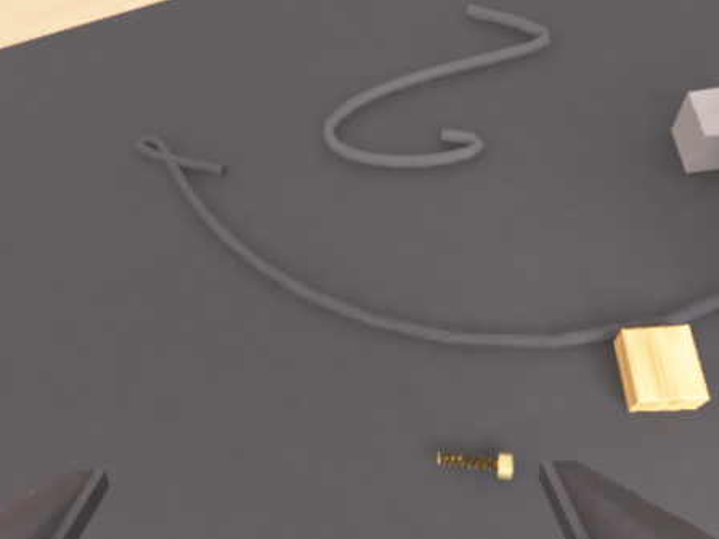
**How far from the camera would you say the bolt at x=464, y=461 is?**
0.209 m.

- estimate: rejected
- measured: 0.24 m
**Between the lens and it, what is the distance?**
0.24 m.

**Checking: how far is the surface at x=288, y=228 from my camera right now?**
0.324 m.

